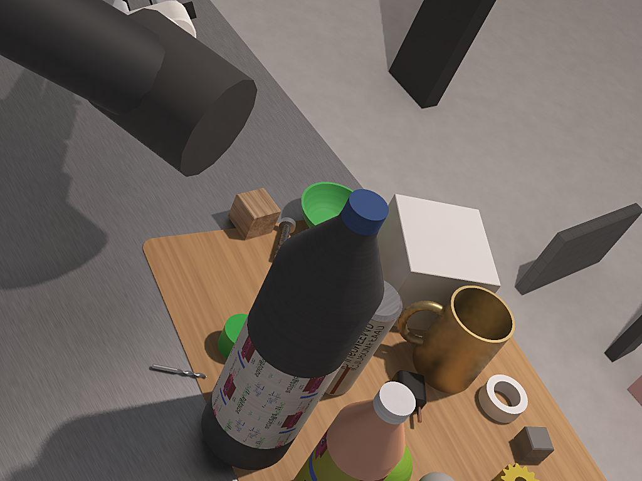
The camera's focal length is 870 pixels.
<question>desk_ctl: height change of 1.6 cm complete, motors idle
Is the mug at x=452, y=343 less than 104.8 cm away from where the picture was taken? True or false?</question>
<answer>True</answer>
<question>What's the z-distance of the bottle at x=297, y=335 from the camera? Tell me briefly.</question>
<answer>I'd say 65.4 cm.</answer>
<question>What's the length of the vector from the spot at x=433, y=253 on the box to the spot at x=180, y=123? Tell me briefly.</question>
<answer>~32.7 cm</answer>
